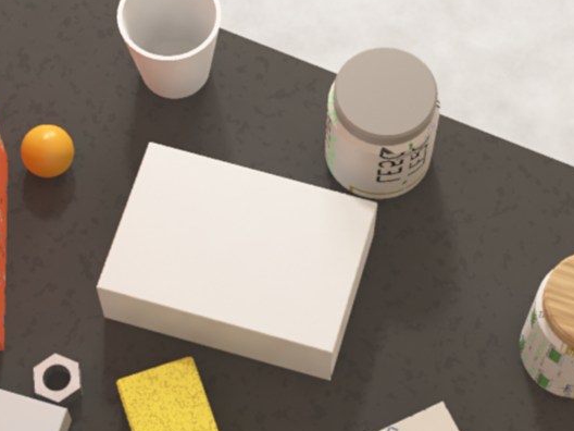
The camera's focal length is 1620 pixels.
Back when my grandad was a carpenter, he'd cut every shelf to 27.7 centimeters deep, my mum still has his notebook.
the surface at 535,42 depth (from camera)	208.1 centimeters.
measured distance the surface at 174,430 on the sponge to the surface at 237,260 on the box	12.8 centimeters.
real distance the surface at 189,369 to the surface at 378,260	17.2 centimeters.
